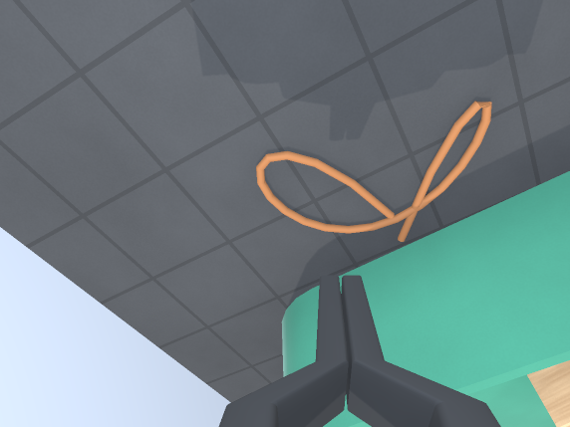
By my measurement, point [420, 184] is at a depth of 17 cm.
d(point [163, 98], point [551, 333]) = 16 cm
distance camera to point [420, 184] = 17 cm
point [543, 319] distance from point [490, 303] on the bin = 2 cm
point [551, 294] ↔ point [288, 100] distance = 12 cm
